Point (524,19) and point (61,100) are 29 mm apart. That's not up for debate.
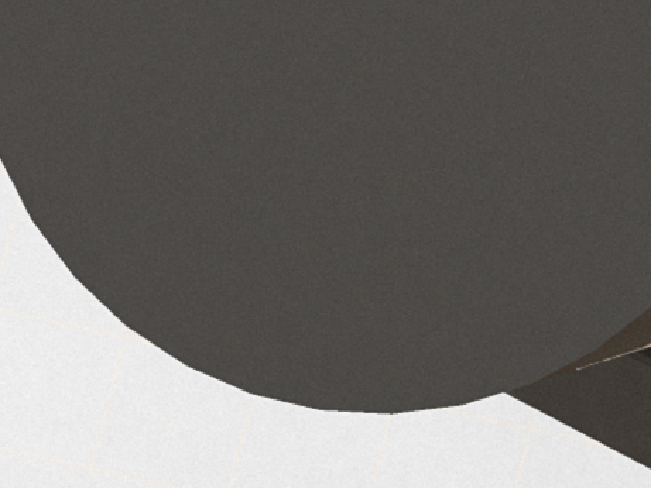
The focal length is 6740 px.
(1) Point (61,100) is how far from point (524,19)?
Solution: 29 mm
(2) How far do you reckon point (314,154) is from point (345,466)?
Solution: roughly 198 mm
